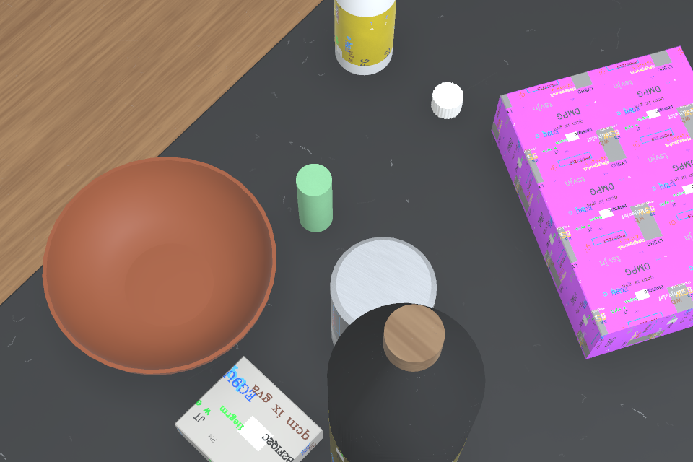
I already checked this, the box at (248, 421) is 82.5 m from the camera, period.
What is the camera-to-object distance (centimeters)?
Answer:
About 82.5 cm, going by the photo. Is 82.5 m a typo?
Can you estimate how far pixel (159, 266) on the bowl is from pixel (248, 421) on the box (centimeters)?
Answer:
15.4 cm
